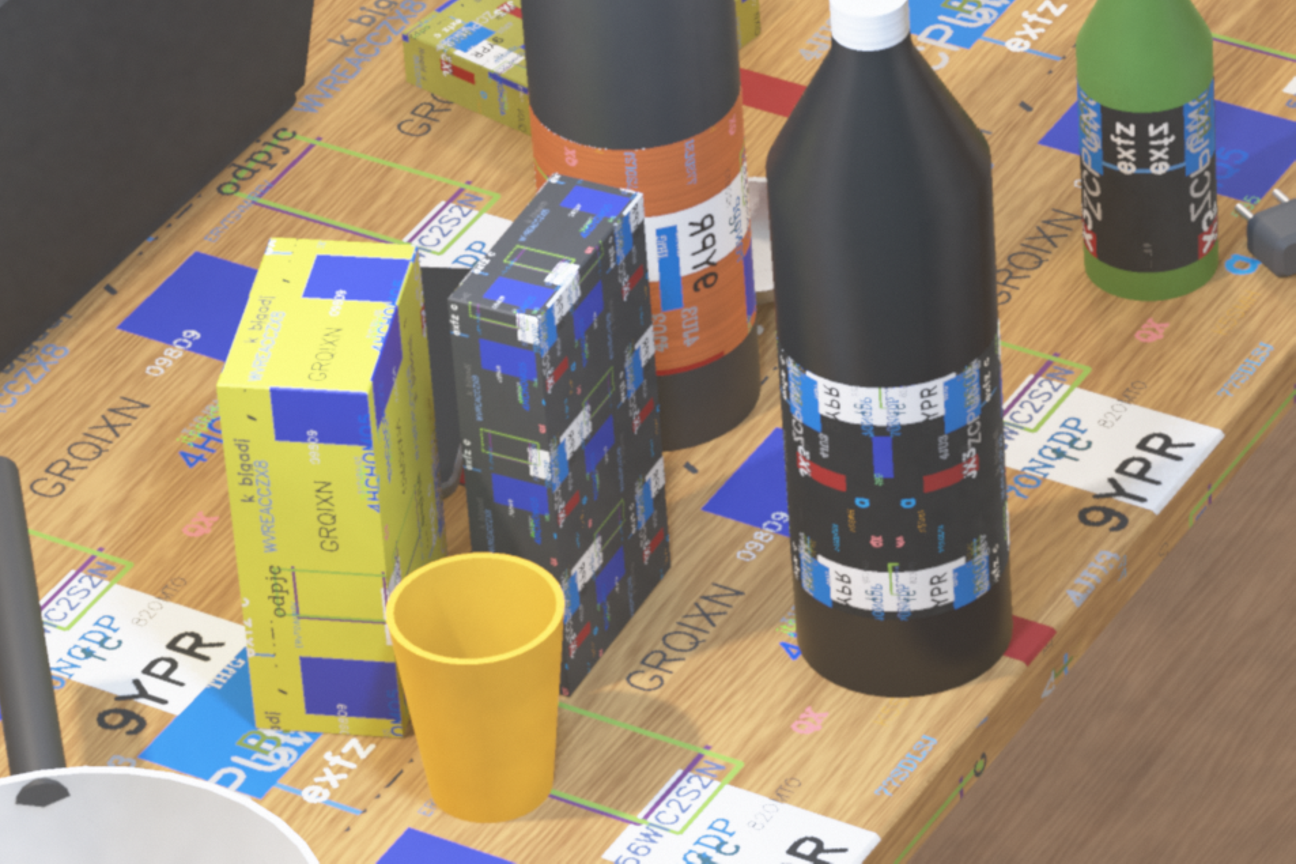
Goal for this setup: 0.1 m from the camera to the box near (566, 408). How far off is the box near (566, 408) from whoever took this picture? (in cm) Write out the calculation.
Real span ≈ 20.6 cm
Edge pixels: (540, 189), (578, 684)
Apparent span = √((578 − 540)² + (684 − 189)²) = 496 px
Focal length ≈ 8160 px
Depth = focal length × real span / apparent span = 8160 × 20.6 / 496 = 338.9 cm
